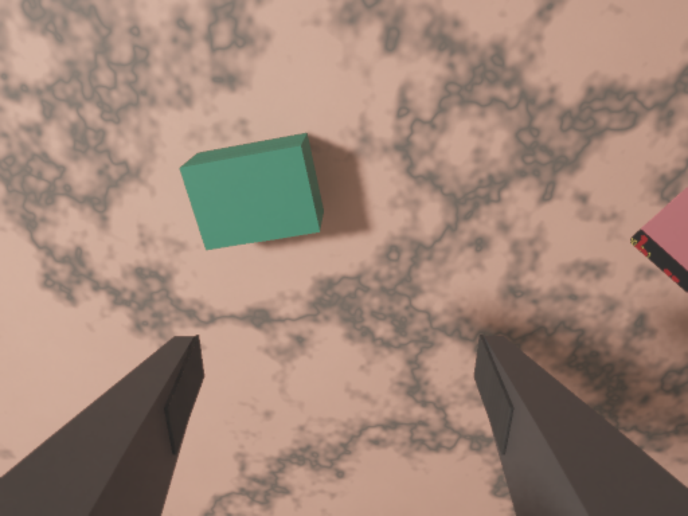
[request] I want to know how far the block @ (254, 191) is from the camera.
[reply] Roughly 221 mm
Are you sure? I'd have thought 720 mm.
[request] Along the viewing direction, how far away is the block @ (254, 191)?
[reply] Roughly 221 mm
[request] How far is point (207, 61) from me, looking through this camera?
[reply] Roughly 225 mm
